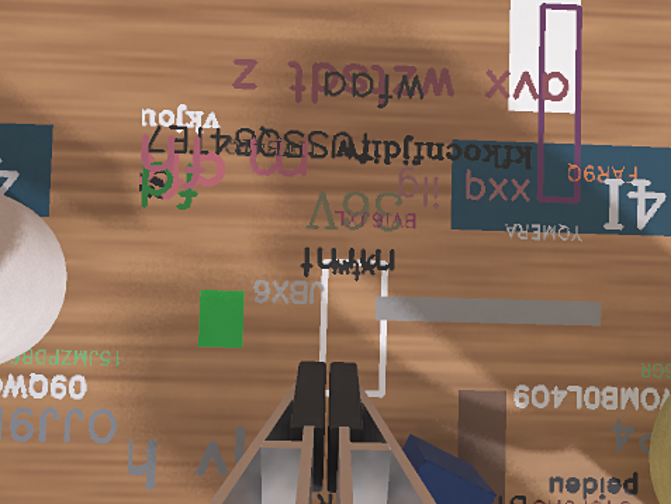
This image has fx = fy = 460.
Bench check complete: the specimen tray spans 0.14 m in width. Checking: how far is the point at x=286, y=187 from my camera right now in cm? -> 17.3
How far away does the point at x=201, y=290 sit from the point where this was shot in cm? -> 16.9
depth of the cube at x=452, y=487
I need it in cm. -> 14.2
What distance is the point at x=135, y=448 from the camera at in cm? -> 16.4
